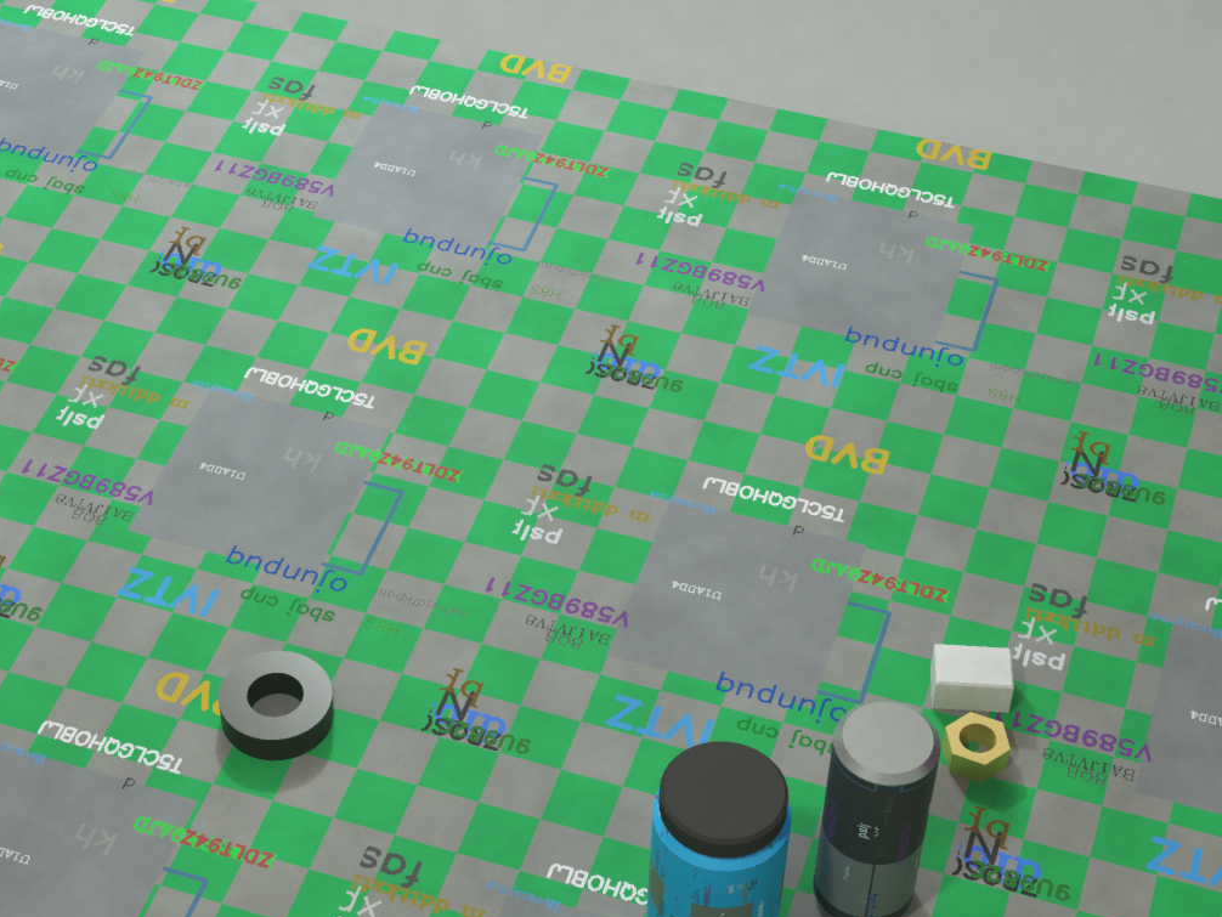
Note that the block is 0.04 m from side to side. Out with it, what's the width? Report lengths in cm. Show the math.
Actual size ≈ 4.0 cm (as stated)
There's nothing to calculate: the width is 4.0 cm.
